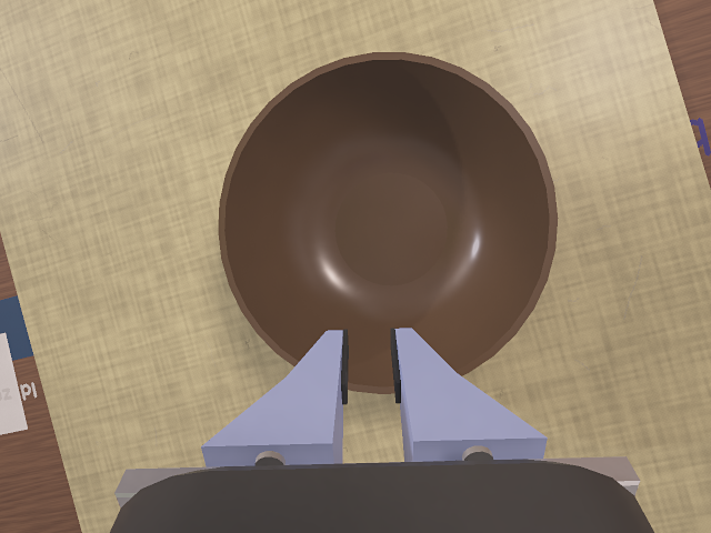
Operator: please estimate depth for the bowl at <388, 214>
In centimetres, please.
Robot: 24.7 centimeters
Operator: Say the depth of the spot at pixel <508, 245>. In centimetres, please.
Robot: 21.9 centimeters
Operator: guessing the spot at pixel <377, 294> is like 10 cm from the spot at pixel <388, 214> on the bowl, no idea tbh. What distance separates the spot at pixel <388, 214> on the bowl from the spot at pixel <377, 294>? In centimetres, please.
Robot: 3.9 centimeters
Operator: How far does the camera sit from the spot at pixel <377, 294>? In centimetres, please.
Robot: 24.8 centimeters
